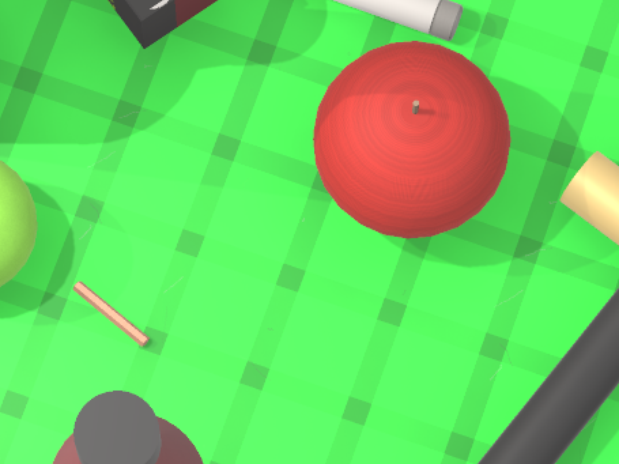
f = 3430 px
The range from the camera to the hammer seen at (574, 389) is 1.41 m.
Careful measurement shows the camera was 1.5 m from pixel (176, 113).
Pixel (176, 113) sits 1.5 m from the camera.
